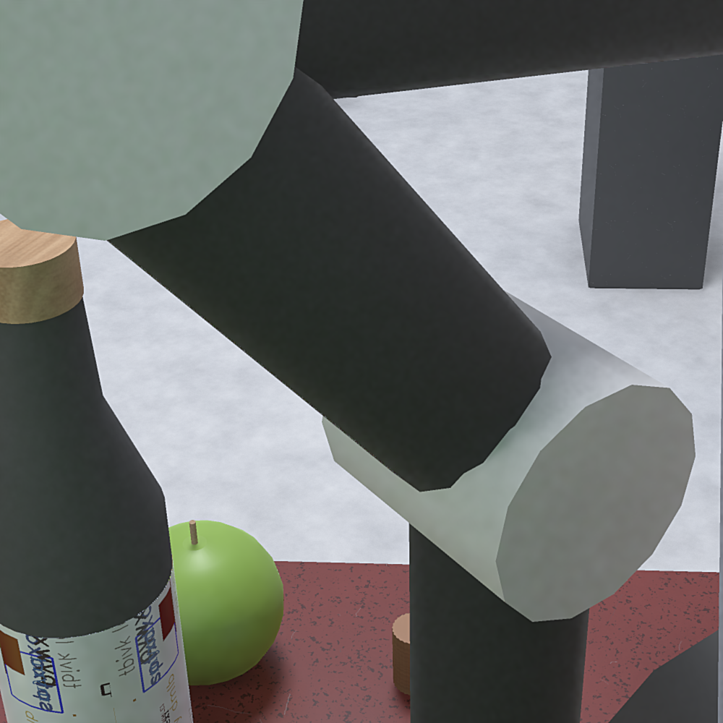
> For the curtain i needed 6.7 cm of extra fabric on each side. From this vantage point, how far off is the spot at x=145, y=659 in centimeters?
43.2
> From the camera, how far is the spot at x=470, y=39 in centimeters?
30.1
